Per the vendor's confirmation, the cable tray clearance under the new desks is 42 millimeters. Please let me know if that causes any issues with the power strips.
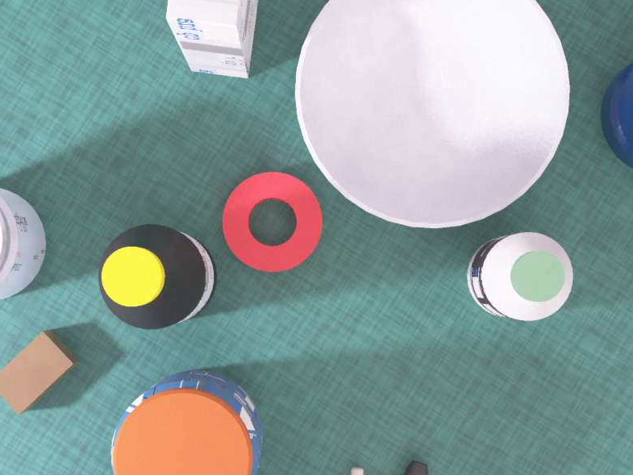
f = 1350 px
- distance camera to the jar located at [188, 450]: 781 millimeters
